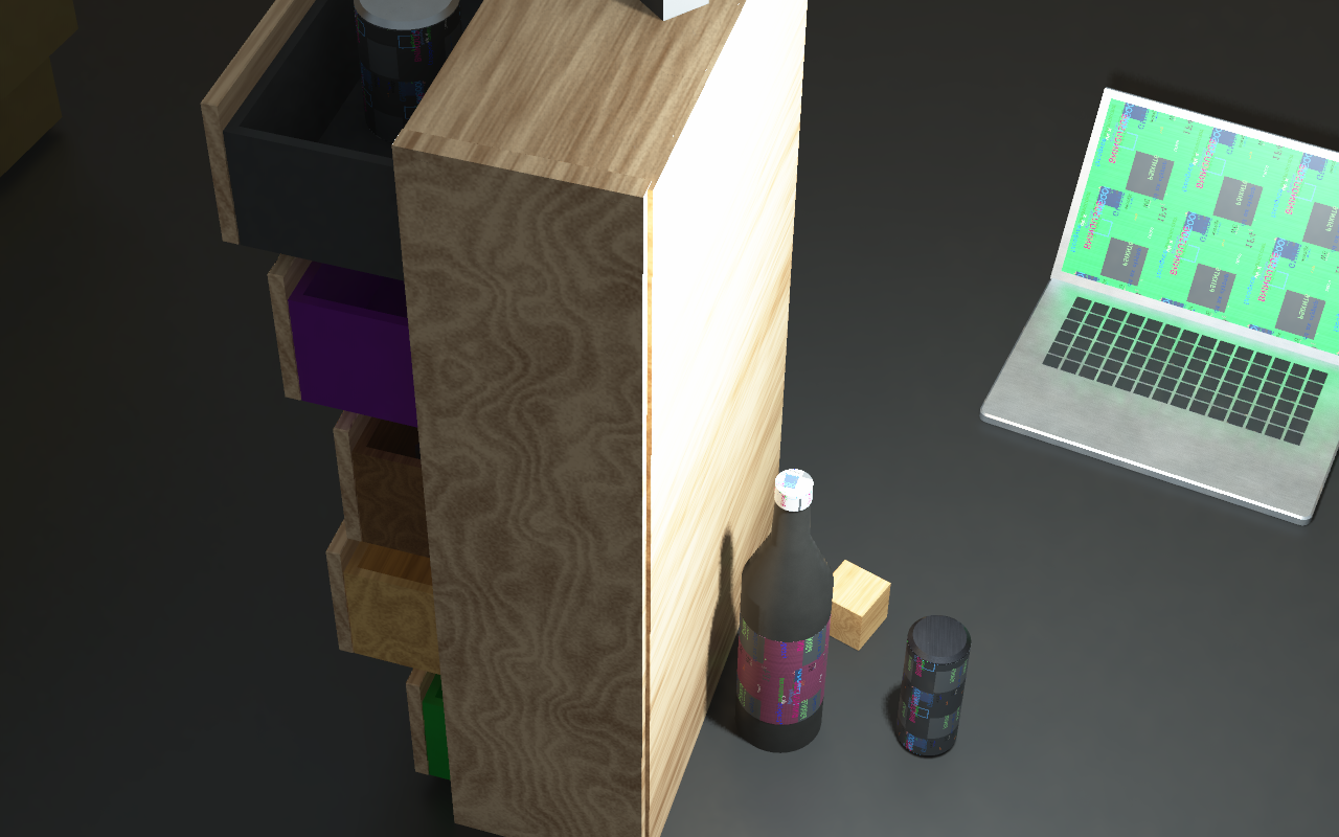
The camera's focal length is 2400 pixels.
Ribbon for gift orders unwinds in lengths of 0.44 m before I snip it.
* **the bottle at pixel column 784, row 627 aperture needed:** 0.07 m.
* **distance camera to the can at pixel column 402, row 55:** 1.66 m.
